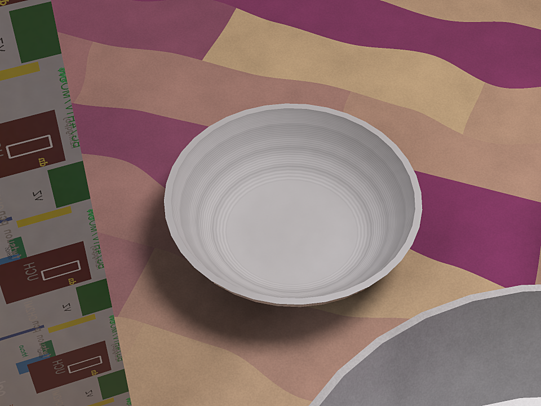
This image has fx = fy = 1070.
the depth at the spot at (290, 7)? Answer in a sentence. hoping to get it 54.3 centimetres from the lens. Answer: It's 58.2 centimetres away.
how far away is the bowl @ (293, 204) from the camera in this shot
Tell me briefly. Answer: Maybe 49 centimetres.
